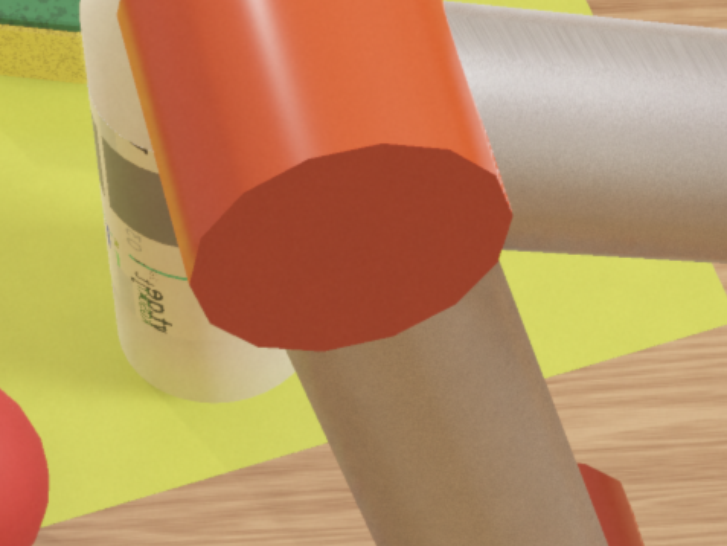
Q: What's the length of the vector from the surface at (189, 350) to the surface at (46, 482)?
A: 8.1 cm
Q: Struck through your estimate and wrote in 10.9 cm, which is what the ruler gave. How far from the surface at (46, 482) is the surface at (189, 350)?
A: I'll go with the given 10.9 cm.
